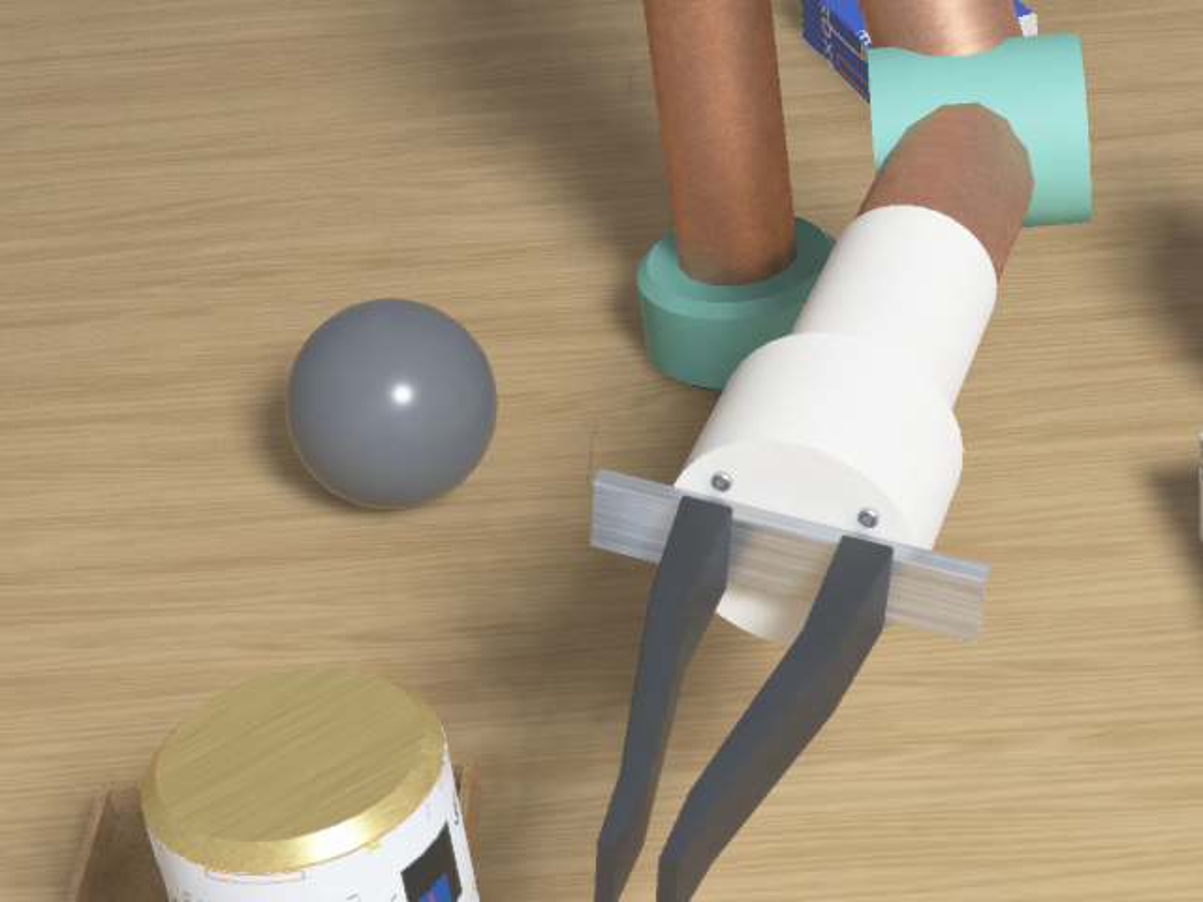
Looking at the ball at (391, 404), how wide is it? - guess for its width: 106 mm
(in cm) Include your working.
Depth ~ 87.0 cm
Edges: (284, 404), (497, 404)
Apparent size = 497 - 284 = 213 px
Focal length ~ 2800 px
Physical size = depth * apparent size / focal length = 87.0 * 213 / 2800 = 6.6 cm
